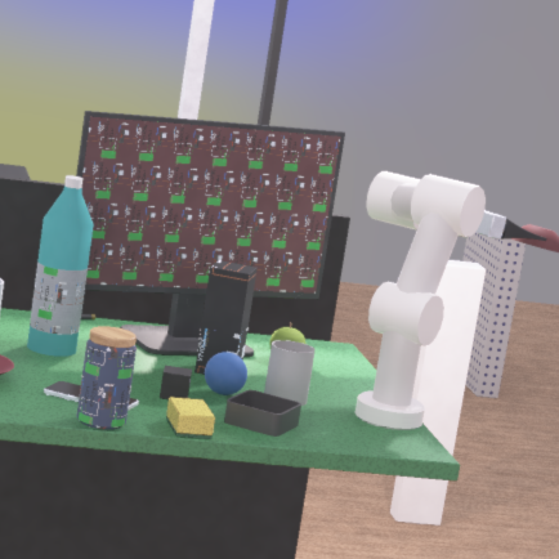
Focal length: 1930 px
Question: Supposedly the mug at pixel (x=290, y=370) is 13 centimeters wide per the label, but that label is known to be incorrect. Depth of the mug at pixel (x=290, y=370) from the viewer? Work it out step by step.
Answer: True span ≈ 7.2 cm
Edge pixels: (268, 368), (310, 375)
Apparent span = √((310 − 268)² + (375 − 368)²) = 43 px
Depth = focal length × true span / apparent span = 1930 × 7.2 / 43 = 323.2 cm
